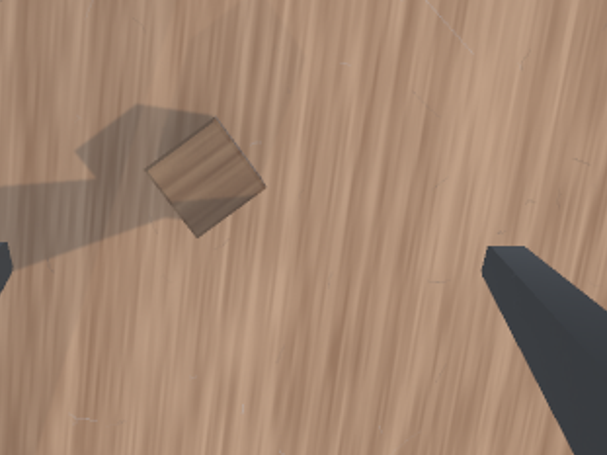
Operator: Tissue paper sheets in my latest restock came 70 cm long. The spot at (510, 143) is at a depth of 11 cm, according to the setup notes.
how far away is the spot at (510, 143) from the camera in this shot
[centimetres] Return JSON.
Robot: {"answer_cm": 11}
